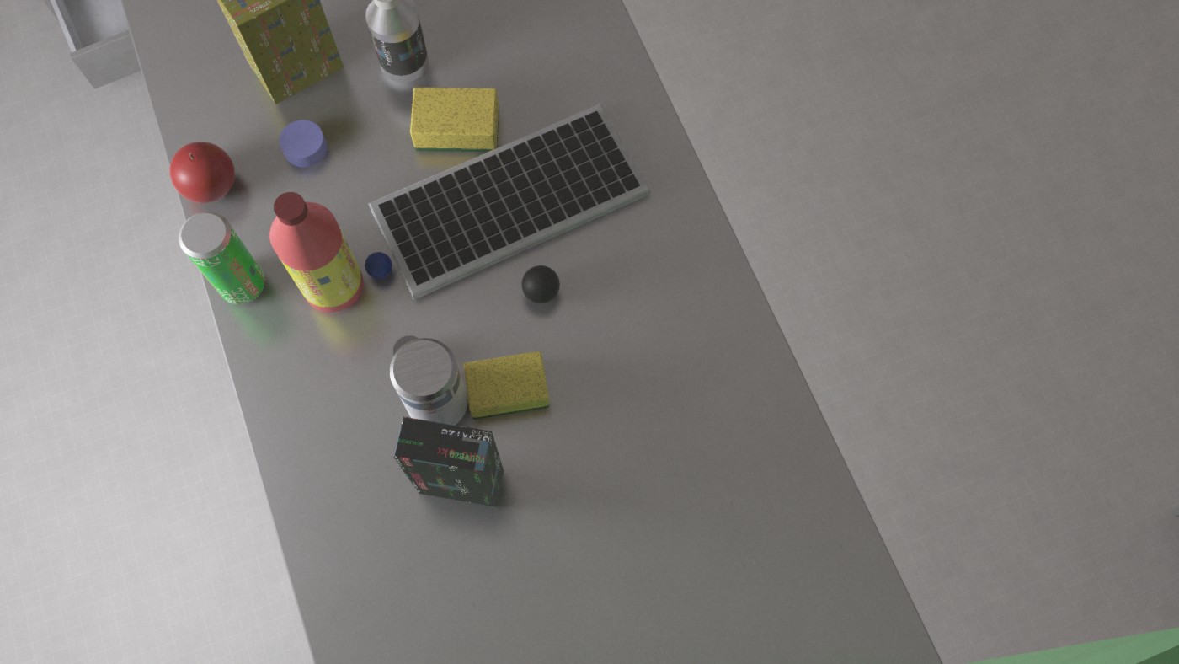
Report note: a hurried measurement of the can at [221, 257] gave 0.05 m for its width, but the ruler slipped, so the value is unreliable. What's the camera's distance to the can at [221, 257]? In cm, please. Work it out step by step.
Real size ≈ 5.1 cm
Opposite edges: (202, 273), (242, 242)
Size in pixels = √((242 − 202)² + (273 − 242)²) = 51 px
Focal length ≈ 1080 px
Depth = focal length × real size / size in pixels = 1080 × 5.1 / 51 = 108.0 cm
